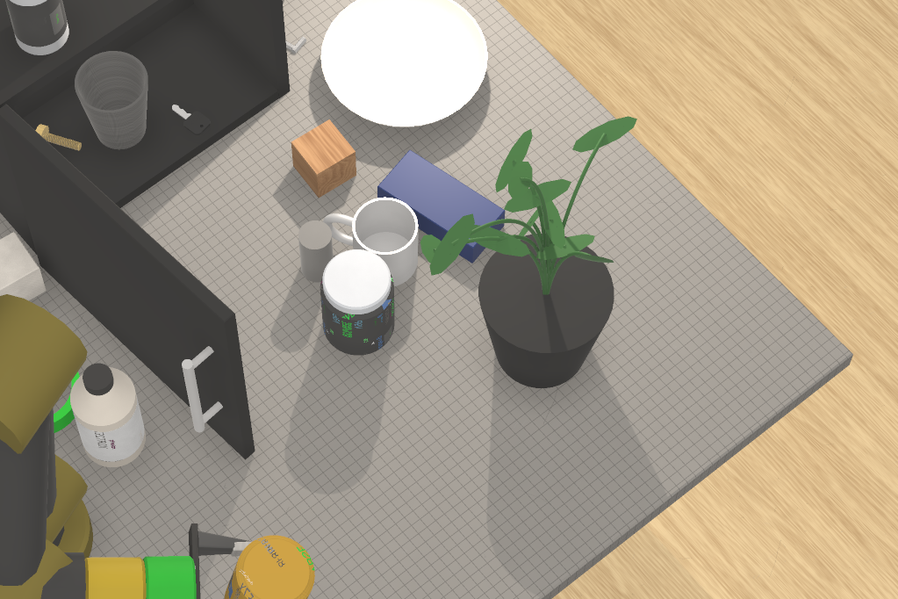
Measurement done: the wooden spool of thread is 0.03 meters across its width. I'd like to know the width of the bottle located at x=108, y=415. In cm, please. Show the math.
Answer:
Depth: about 234.4 cm
Edge pixels: (76, 423), (138, 406)
Apparent size = sqrt((138 - 76)^2 + (423 - 406)^2) = 64 px
Focal length: about 2300 px
Actual size = depth * apparent size / focal length = 234.4 * 64 / 2300 = 6.5 cm
